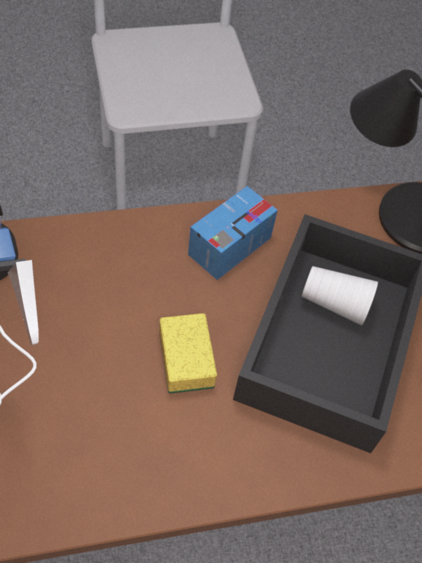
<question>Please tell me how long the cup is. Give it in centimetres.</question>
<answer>9.6cm</answer>
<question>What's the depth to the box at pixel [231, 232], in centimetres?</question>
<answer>107.8cm</answer>
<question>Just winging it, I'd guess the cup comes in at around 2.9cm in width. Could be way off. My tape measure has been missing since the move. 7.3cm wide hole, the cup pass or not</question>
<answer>yes</answer>
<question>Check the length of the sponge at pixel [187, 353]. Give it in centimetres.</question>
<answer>10.7cm</answer>
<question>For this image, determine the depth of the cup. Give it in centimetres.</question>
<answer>104.4cm</answer>
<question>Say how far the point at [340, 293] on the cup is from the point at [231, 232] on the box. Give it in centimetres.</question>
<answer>18.5cm</answer>
